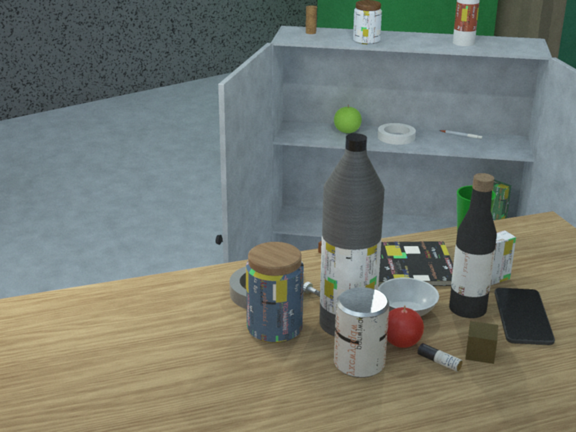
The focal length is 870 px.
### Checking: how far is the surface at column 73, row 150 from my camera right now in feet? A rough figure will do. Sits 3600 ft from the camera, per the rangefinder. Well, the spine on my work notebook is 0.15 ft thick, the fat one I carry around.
That 3600 ft doesn't fit this picture. I'd estimate 13 ft.

